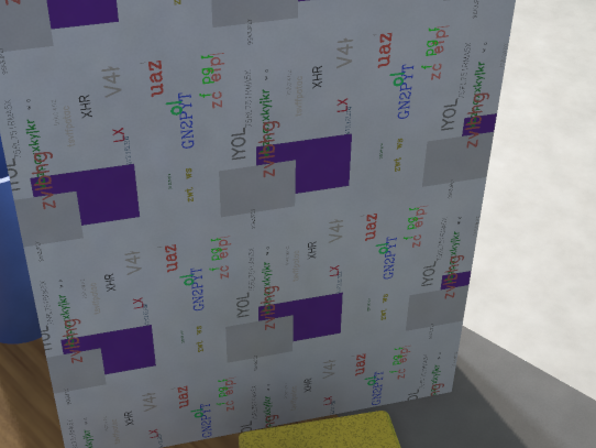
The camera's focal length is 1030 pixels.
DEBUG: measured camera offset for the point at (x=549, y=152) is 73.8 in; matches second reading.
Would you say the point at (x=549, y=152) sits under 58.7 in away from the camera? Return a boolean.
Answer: False
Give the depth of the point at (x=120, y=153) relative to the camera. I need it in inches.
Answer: 14.5 in.
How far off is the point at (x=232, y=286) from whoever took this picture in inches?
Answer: 16.7 in.
